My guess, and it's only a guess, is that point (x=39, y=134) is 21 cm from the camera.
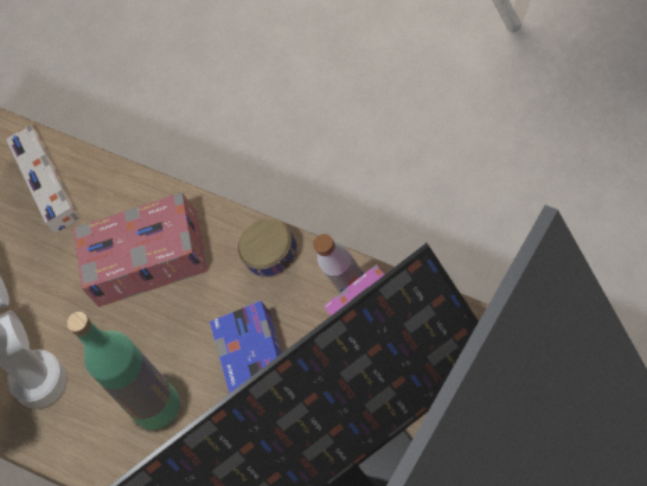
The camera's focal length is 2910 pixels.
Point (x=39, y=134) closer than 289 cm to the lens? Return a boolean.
False
